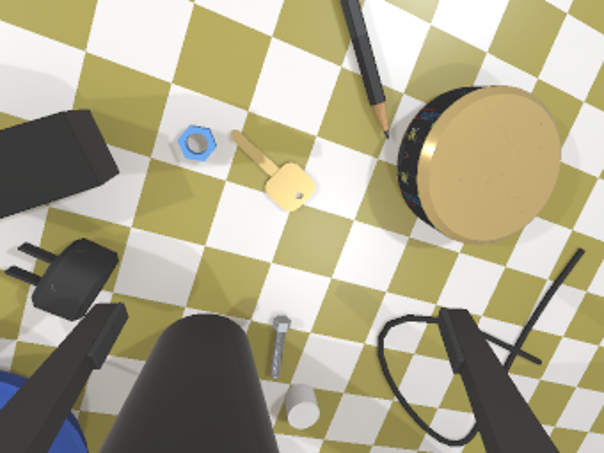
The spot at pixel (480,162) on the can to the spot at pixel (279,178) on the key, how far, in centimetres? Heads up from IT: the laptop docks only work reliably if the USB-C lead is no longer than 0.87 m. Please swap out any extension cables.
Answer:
10.5 cm
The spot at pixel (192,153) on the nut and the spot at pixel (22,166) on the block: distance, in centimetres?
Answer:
6.8 cm
